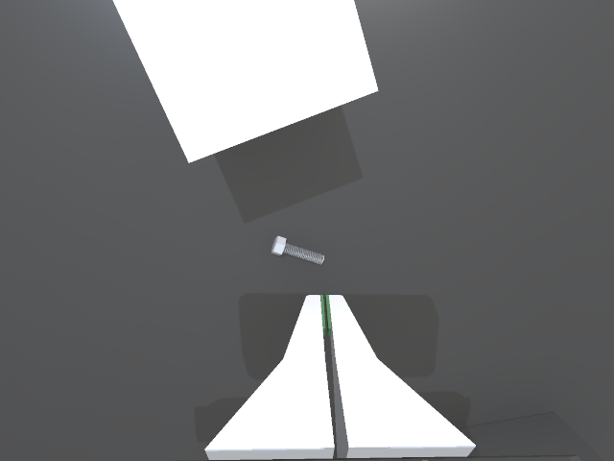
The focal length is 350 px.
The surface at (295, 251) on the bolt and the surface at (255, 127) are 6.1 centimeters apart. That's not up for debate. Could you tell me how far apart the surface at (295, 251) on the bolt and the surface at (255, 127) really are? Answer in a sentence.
Between the surface at (295, 251) on the bolt and the surface at (255, 127), the distance is 6.1 centimeters.
